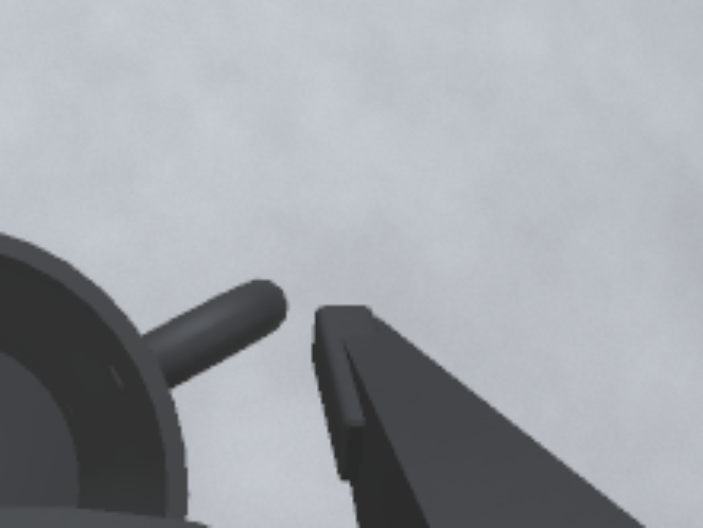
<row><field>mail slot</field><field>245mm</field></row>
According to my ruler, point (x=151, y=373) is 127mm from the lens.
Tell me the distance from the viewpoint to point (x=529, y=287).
Approximately 250mm

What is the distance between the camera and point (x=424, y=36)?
Approximately 254mm

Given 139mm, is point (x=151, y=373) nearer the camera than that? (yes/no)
Yes

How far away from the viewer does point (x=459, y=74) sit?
Approximately 255mm

